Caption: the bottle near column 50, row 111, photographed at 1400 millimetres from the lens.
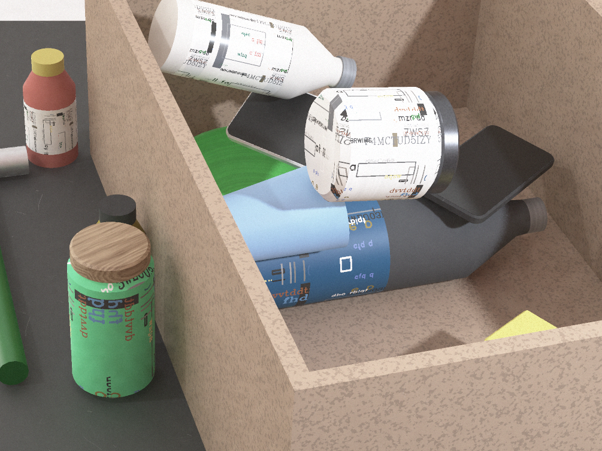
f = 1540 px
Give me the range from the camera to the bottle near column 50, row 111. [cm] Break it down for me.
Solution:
Distance = 140.0 cm (as stated)
No estimate is needed, so the answer is 140.0 cm.
